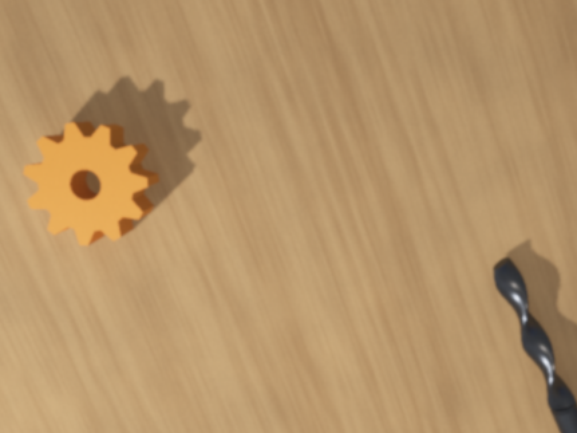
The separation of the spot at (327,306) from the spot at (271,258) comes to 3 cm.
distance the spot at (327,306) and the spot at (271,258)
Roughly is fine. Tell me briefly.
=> Based on your figure, 3 cm.
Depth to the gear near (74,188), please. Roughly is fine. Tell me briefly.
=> That's 24 cm.
